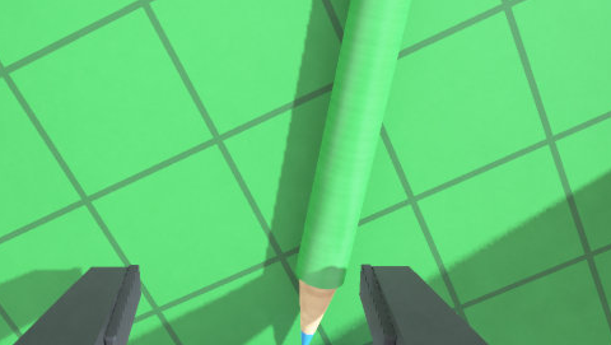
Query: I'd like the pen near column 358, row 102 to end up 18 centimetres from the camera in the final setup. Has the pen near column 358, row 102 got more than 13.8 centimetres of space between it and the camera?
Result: No.
